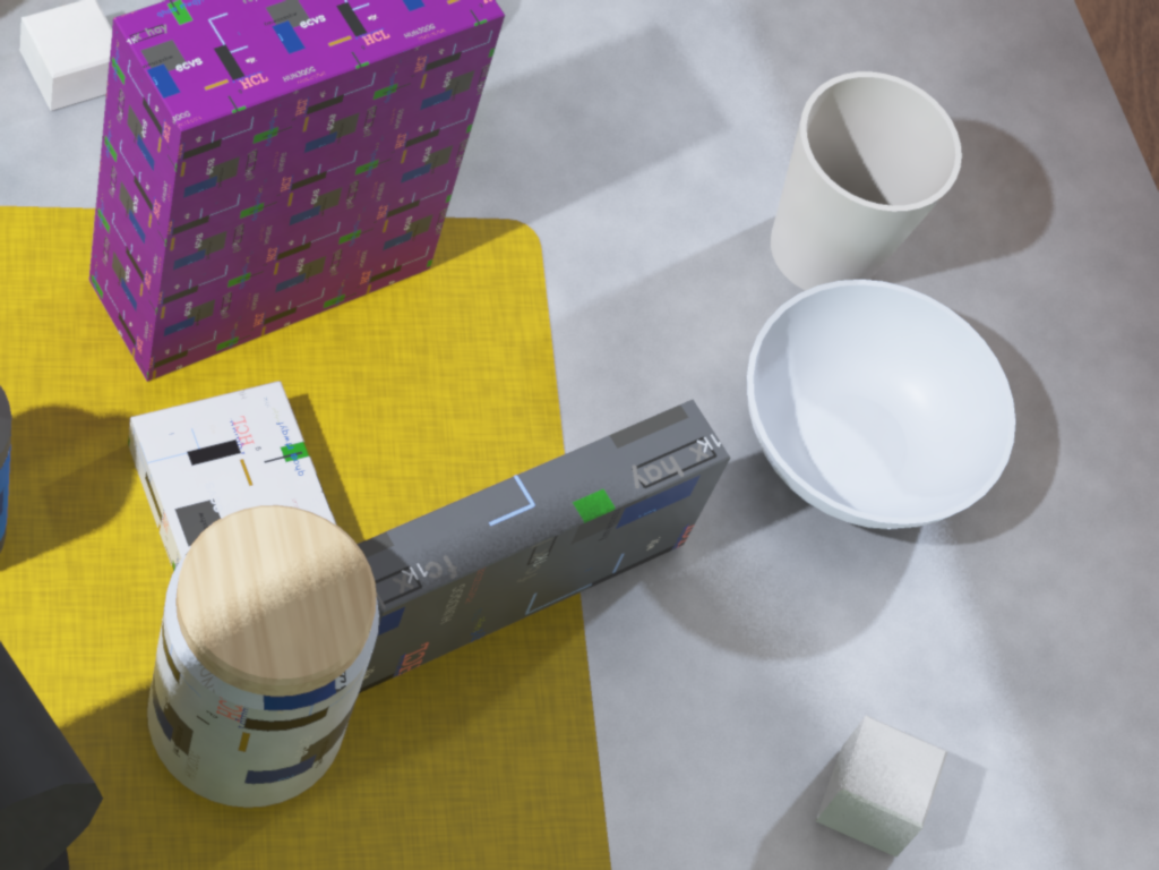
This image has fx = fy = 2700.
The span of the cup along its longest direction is 10.5 cm.
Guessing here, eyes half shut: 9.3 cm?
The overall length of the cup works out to 10.5 cm.
